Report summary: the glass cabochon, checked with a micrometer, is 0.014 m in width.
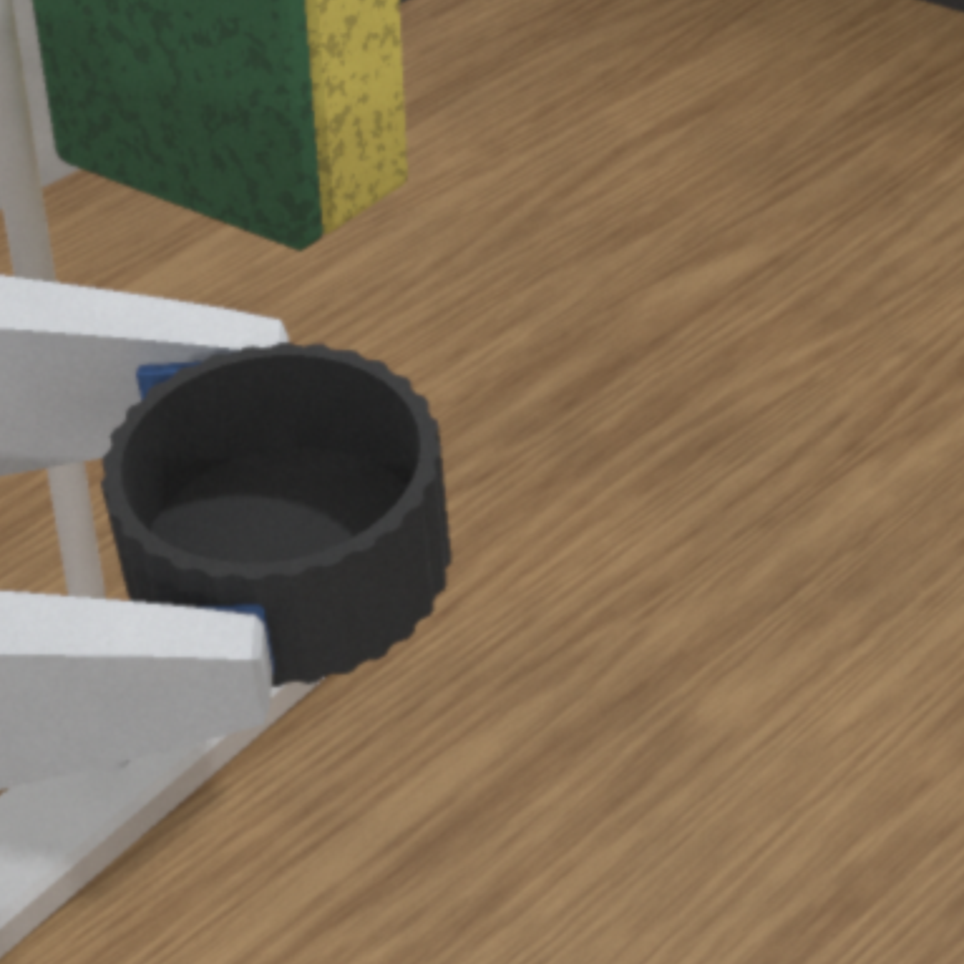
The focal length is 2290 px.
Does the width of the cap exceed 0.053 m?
No
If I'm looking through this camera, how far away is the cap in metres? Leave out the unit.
0.259
